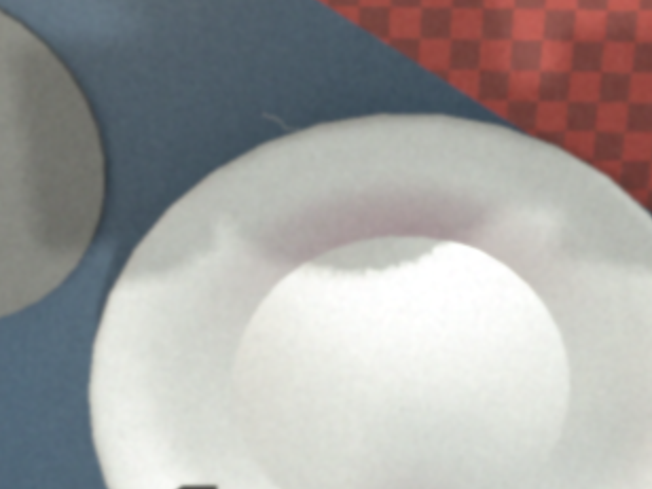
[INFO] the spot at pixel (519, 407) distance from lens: 11 inches
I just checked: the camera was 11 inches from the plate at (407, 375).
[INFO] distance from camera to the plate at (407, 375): 11 inches
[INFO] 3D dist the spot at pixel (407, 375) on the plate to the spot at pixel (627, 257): 3 inches
